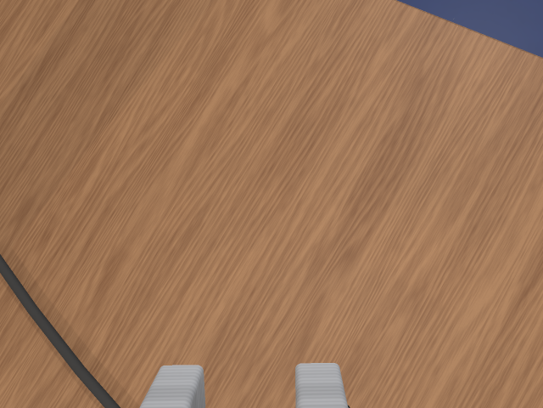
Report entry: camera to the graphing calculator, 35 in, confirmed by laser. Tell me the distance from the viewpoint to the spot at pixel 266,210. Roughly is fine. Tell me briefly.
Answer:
Approximately 10 in.
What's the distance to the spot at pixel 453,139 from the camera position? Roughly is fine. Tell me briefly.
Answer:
10 in or so.
